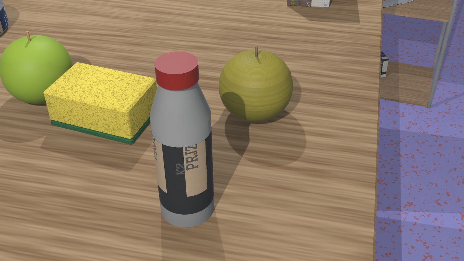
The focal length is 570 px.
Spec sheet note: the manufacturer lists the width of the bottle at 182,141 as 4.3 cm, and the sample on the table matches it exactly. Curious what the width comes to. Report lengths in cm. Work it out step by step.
Physical size ≈ 4.3 cm (as stated)
Answer: 4.3 cm
